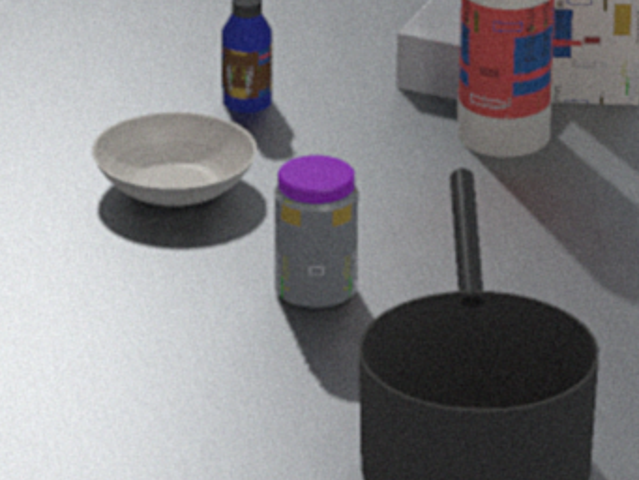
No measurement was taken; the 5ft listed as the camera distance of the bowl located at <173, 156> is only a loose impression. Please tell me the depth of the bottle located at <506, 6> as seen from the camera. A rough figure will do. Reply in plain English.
In camera coordinates, the bottle located at <506, 6> has a depth of 14ft.

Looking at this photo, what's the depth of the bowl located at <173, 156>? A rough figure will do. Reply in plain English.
Seen from the camera, the bowl located at <173, 156> lies at a depth of 14ft.

